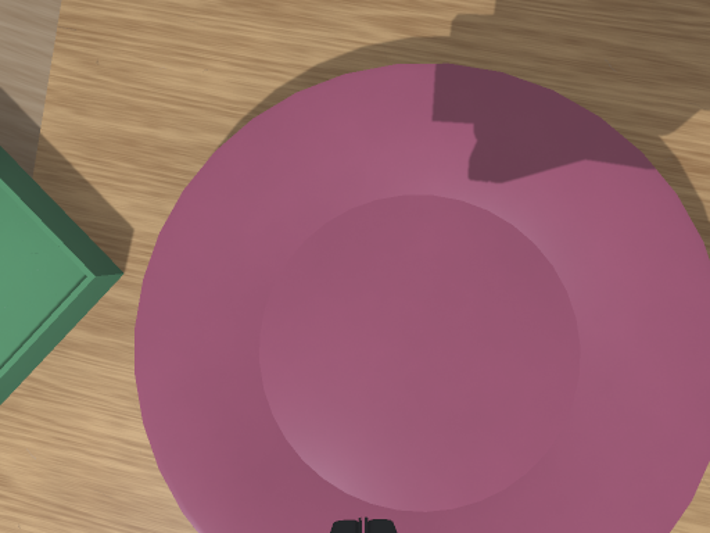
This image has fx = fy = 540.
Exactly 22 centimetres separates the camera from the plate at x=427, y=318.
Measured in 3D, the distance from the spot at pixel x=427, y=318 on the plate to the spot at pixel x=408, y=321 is 0.8 centimetres.
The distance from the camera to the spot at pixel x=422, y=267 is 21.9 centimetres.
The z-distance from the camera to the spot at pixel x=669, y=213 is 19.8 centimetres.
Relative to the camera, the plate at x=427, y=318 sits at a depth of 22 centimetres.
